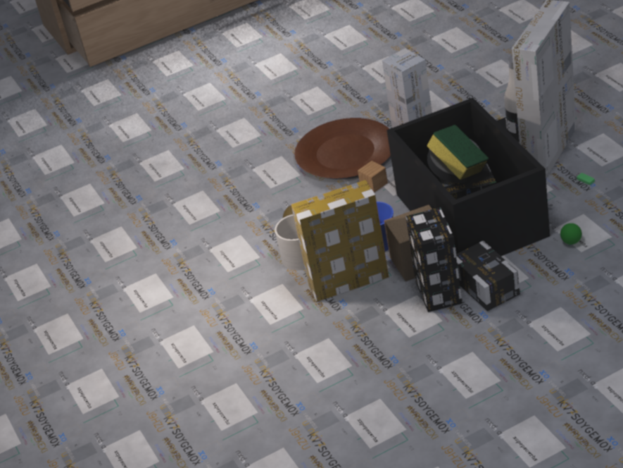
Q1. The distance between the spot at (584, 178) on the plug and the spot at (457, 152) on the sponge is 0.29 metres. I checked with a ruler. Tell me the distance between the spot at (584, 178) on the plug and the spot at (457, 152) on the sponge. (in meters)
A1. 0.29 metres

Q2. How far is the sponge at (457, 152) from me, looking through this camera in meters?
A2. About 2.61 metres

